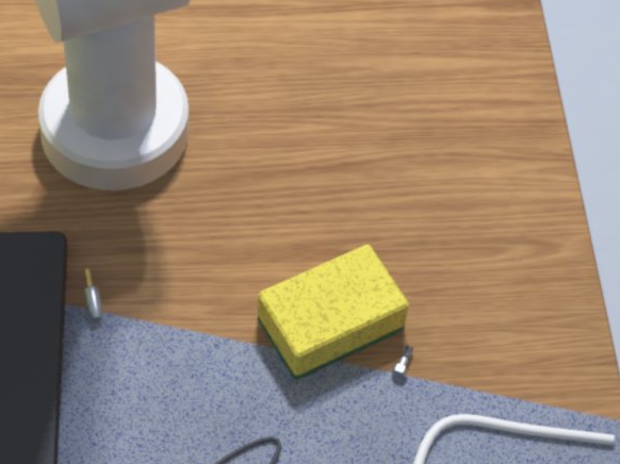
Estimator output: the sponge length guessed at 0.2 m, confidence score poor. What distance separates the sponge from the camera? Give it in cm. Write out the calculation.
True size: about 9.5 cm
Edge pixels: (269, 340), (394, 282)
Size in the image = sqrt((394 - 269)^2 + (340 - 282)^2) = 138 px
Focal length: about 1780 px
Depth = focal length * true size / size in the image = 1780 * 9.5 / 138 = 122.5 cm
